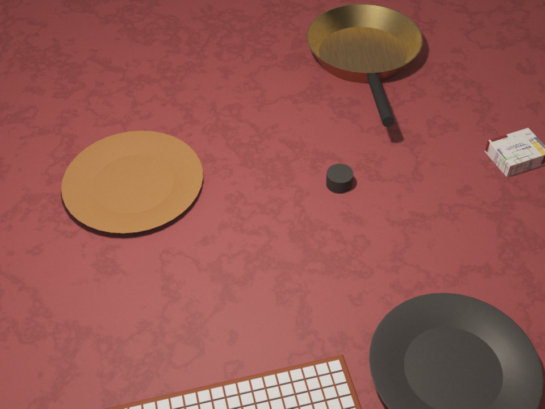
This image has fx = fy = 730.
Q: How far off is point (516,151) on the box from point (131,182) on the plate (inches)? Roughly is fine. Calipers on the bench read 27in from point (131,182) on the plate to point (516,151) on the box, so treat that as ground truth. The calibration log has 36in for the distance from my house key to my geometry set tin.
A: 27in
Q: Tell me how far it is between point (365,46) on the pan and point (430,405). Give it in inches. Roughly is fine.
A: around 32in
